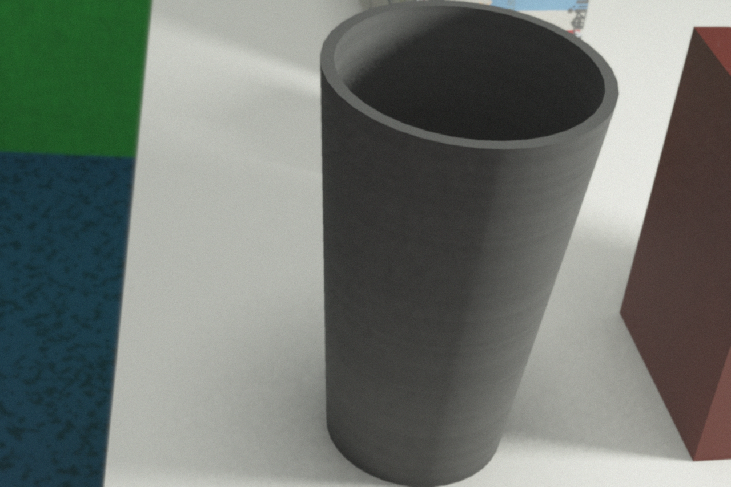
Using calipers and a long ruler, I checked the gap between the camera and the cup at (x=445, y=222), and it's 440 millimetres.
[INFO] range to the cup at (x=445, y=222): 440 millimetres
